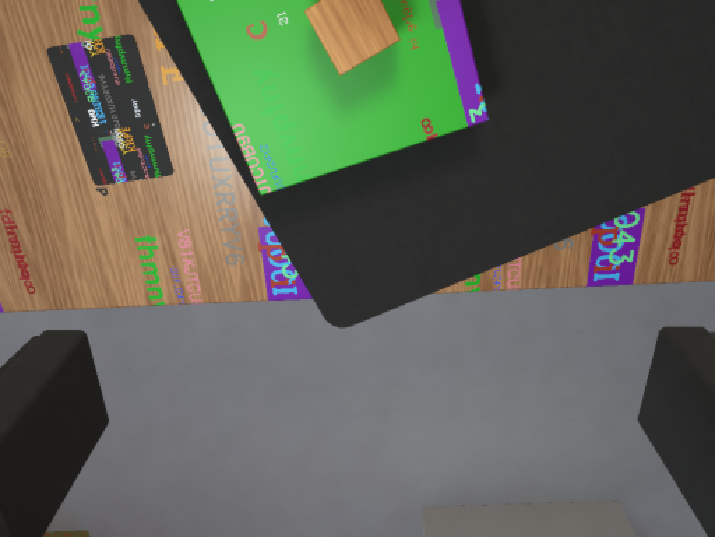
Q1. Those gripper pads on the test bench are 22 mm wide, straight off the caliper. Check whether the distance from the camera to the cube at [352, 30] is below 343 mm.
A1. yes

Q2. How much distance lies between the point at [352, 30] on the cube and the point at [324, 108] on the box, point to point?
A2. approximately 55 mm

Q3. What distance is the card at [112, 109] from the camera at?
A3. approximately 364 mm

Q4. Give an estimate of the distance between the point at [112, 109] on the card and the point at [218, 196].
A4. approximately 82 mm

